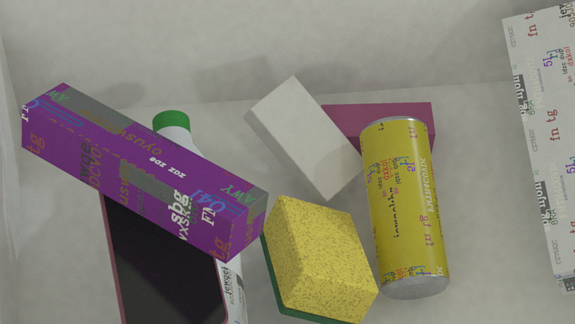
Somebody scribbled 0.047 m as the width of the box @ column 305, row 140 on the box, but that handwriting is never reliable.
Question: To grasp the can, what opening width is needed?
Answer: 0.052 m

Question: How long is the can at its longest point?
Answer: 0.14 m

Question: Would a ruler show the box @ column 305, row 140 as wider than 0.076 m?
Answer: nope

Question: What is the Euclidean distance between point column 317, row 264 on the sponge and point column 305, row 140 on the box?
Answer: 0.131 m

